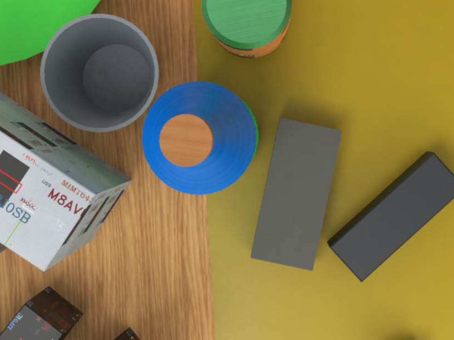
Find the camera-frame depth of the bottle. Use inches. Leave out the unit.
25.2

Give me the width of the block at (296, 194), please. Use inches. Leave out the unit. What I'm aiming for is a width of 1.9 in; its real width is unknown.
2

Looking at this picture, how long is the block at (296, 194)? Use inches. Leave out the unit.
4.5

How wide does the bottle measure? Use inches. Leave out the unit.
2.9

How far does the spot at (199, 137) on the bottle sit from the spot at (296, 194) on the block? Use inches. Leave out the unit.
10.8

